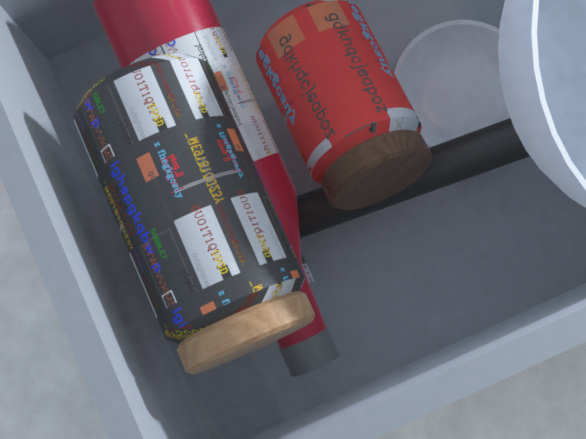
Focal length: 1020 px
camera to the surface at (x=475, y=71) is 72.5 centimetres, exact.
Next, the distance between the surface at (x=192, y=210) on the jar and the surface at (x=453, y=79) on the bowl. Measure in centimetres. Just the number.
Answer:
28.9
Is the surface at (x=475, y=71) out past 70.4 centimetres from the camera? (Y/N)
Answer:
Y
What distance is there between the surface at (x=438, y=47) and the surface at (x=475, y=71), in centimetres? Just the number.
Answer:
3.2
